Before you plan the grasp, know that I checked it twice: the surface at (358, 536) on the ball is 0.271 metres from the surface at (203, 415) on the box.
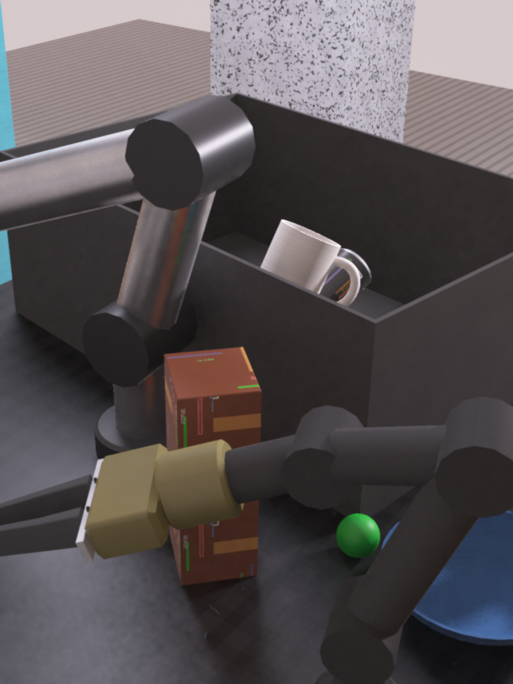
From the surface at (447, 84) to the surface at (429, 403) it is 6.86 metres.
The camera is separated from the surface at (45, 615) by 1.184 metres.
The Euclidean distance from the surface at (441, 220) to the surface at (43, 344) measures 0.703 metres.
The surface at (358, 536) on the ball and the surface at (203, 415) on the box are 0.271 metres apart.
